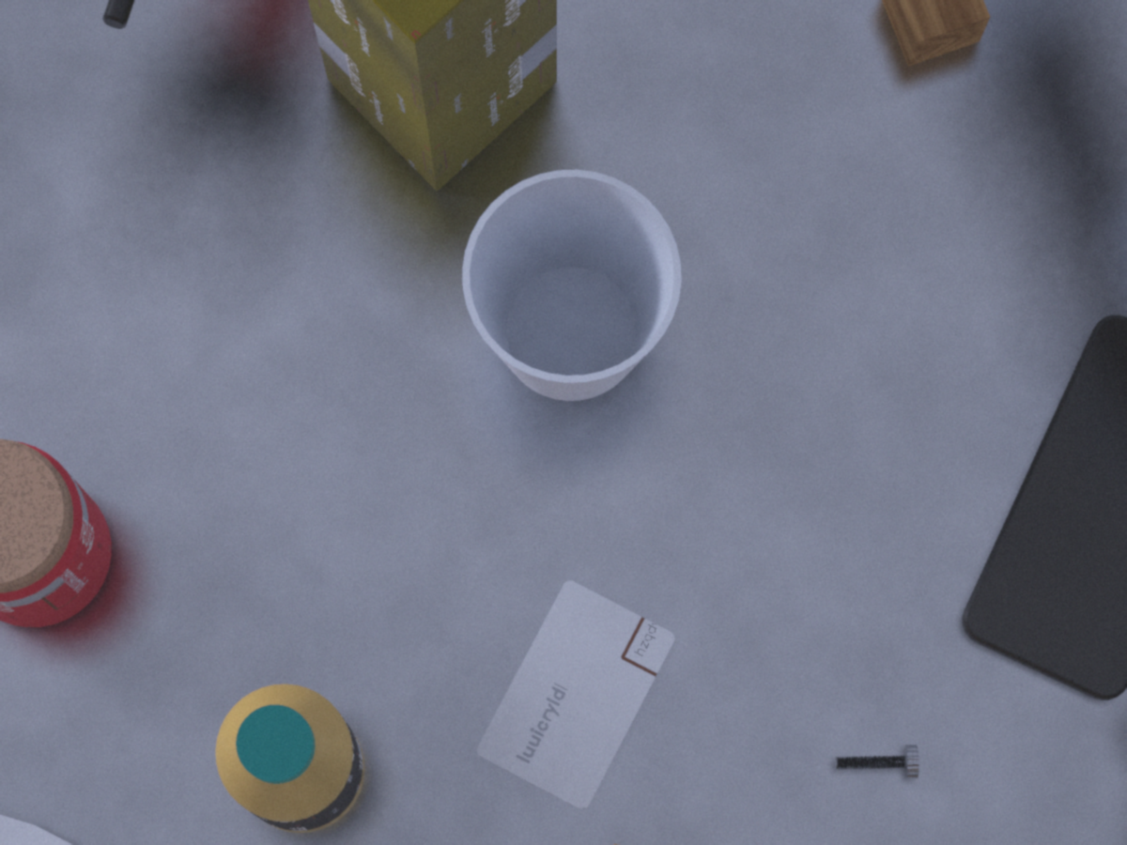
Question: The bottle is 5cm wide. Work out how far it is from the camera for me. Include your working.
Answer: Physical size = 5.0 cm (given)
Edges: (243, 806), (338, 712)
Size in pixels = sqrt((338 - 243)^2 + (806 - 712)^2) = 134 px
Focal length: about 3100 px
Distance = focal length * physical size / size in pixels = 3100 * 5.0 / 134 = 115.7 cm
